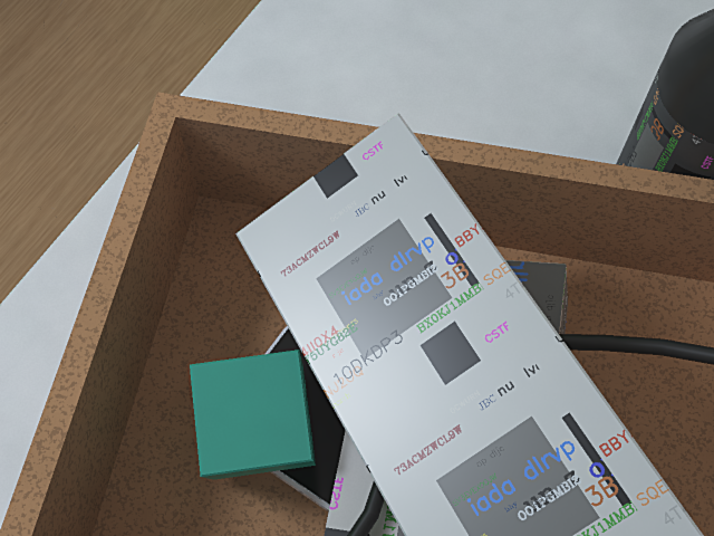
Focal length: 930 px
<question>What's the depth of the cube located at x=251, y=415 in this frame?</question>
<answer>388 mm.</answer>
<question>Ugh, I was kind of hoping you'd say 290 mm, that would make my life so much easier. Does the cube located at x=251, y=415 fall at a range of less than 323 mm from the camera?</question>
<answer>No.</answer>
